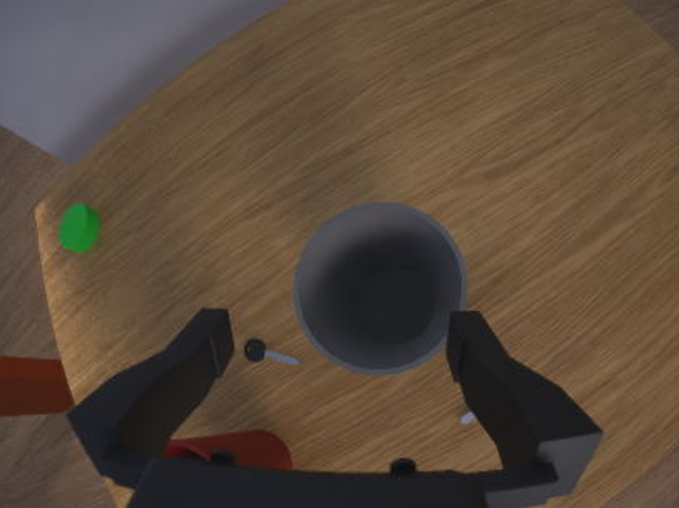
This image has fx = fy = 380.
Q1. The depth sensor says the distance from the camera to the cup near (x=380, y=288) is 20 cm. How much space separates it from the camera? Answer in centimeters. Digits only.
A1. 20

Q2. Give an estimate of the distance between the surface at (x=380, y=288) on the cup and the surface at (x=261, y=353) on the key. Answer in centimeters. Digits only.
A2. 8

